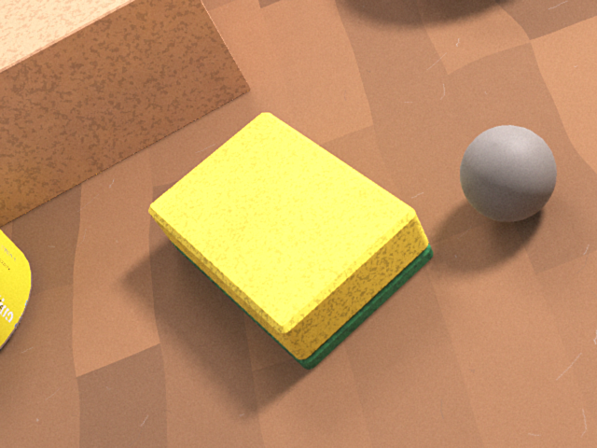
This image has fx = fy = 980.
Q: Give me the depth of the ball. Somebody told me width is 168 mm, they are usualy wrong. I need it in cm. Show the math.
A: Physical size ≈ 3.5 cm
Edges: (460, 173), (556, 173)
Apparent size = 556 − 460 = 96 px
Depth = focal length × physical size / apparent size = 980 × 3.5 / 96 = 35.7 cm
